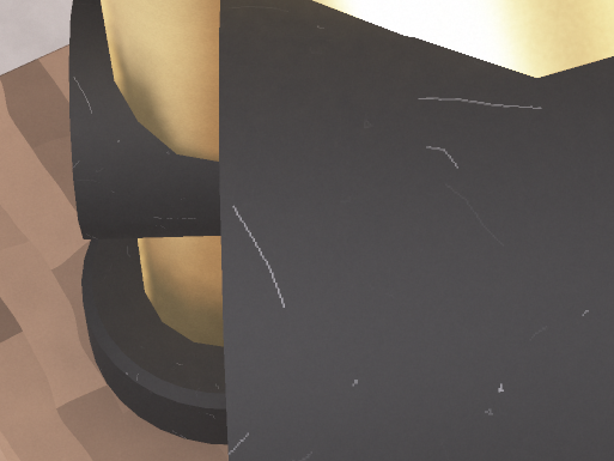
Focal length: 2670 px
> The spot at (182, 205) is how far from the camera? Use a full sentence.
Relative to the camera, the spot at (182, 205) sits at a depth of 846 mm.
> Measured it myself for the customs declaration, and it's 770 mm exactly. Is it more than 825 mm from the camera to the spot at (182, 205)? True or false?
false
